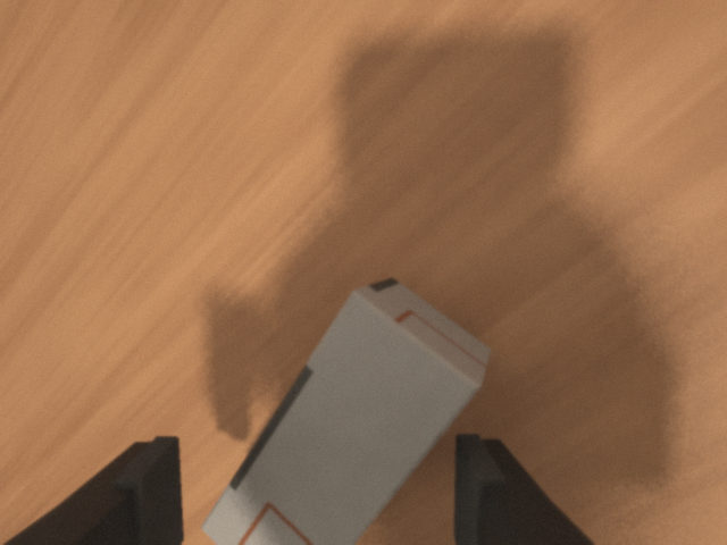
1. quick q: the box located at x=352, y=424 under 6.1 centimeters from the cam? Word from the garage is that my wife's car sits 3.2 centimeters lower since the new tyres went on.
no
